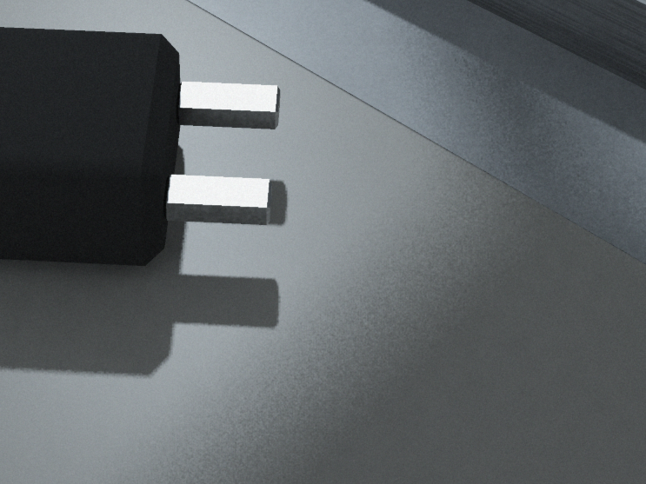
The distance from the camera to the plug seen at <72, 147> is 0.351 m.
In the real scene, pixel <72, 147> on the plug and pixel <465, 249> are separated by 0.066 m, point to point.
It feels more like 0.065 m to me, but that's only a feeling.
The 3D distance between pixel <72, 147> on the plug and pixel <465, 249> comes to 0.066 m.
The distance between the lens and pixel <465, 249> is 0.368 m.
